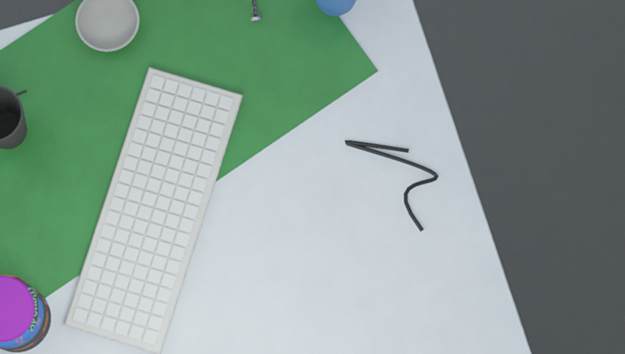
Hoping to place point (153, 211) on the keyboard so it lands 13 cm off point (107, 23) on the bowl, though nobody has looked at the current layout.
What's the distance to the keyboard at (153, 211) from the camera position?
Around 222 cm.
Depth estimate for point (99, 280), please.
Around 220 cm.
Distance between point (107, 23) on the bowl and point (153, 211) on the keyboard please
Around 26 cm.
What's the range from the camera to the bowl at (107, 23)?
Around 227 cm.
